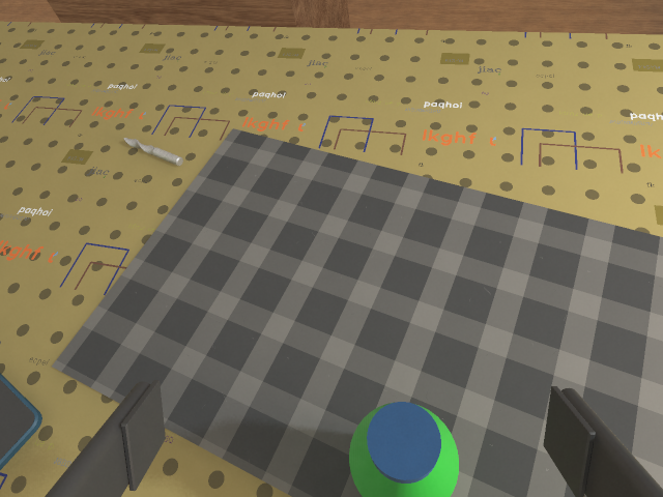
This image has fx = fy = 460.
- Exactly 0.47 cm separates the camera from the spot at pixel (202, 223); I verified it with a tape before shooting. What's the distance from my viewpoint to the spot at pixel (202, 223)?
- Roughly 0.468 m. The 0.47 cm figure must have the wrong number or unit.
